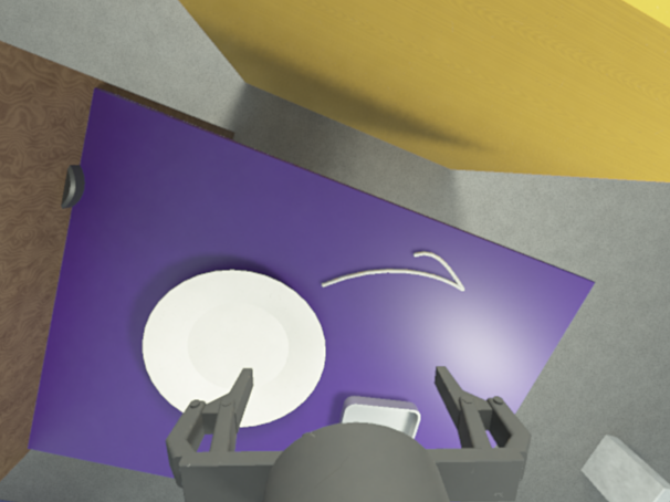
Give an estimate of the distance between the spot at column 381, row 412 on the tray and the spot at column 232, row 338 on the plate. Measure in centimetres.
27.4cm
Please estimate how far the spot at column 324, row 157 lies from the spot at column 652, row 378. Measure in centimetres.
182.2cm
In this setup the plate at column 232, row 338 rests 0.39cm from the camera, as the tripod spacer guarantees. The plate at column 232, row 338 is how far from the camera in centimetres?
Roughly 46.6cm. The 0.39cm figure must have the wrong number or unit.
